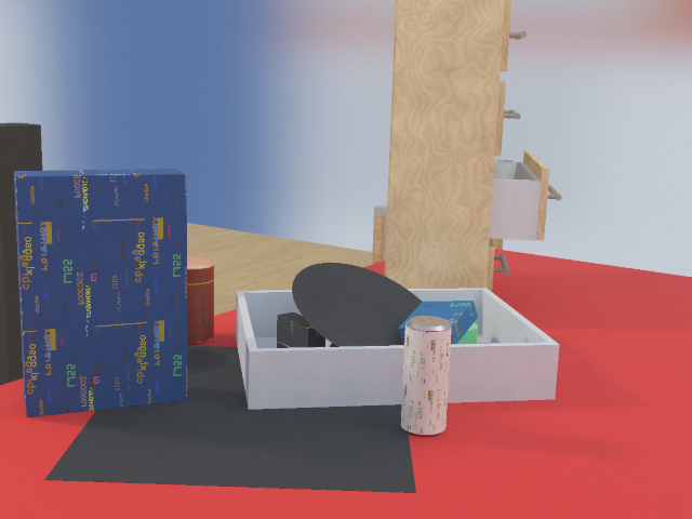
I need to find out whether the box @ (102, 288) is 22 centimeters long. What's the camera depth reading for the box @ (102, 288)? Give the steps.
True span ≈ 29.1 cm
Edge pixels: (100, 170), (105, 409)
Span in pixels = √((105 - 100)² + (409 - 170)²) = 239 px
Focal length ≈ 920 px
Distance from the camera = focal length × true span / span in pixels = 920 × 29.1 / 239 = 112.0 cm
